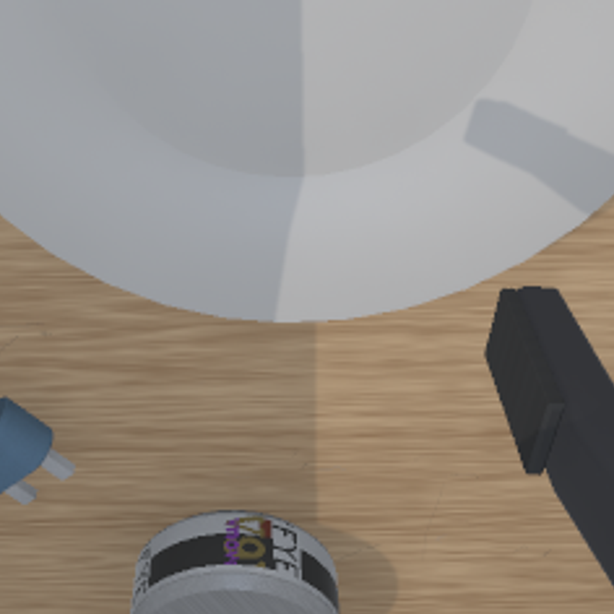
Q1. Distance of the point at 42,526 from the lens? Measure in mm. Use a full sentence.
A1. The distance from the camera to the point at 42,526 is 382mm.

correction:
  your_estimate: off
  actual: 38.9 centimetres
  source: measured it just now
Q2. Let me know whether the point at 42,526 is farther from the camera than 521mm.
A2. no

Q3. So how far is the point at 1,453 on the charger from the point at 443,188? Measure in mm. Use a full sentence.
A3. The point at 1,453 on the charger and the point at 443,188 are 185mm apart.

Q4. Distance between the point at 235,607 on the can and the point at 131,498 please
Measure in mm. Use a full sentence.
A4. The segment joining the point at 235,607 on the can and the point at 131,498 has a length of 59mm.

